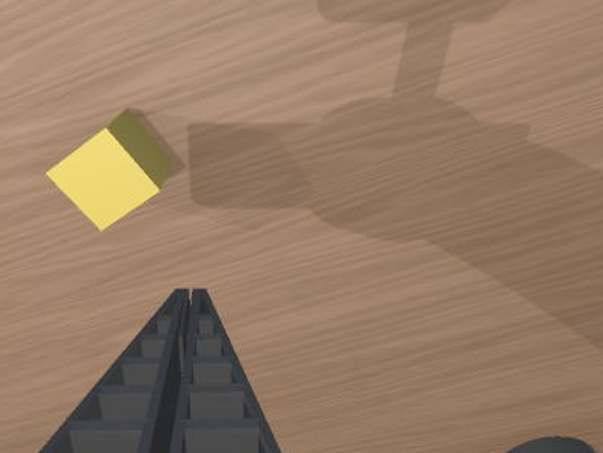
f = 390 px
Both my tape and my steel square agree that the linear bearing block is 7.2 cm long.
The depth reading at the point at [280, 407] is 34.6 cm.
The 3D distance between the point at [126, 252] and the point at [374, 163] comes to 17 cm.
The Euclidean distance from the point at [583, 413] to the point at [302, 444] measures 22.8 cm.
